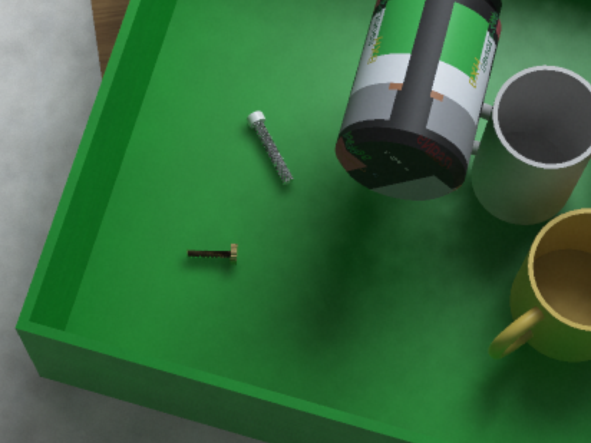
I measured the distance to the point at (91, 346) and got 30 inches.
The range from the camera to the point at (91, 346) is 30 inches.
